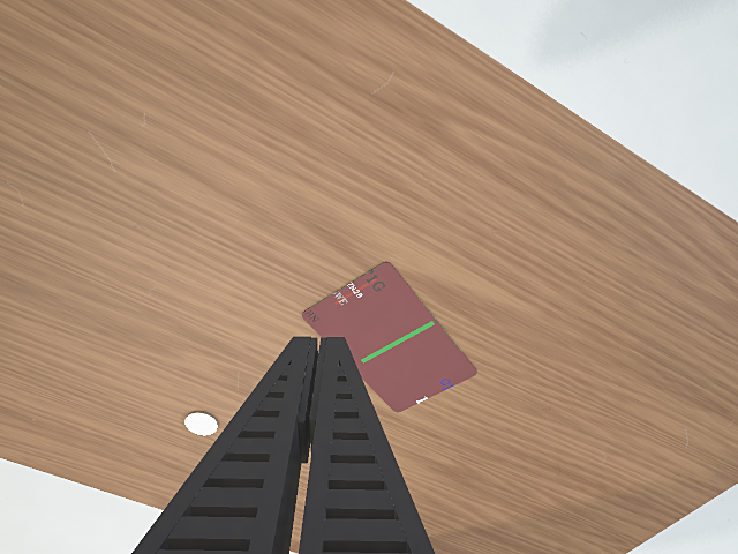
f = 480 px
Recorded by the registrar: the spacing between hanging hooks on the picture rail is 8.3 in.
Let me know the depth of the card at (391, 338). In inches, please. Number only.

9.7

